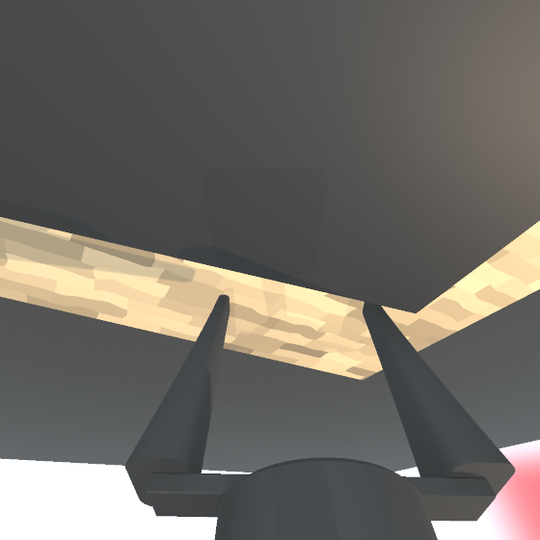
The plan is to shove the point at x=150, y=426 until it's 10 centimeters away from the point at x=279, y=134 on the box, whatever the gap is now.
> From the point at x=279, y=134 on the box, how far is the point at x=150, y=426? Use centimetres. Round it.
~11 centimeters
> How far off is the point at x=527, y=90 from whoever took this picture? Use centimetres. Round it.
9 centimeters from the camera.
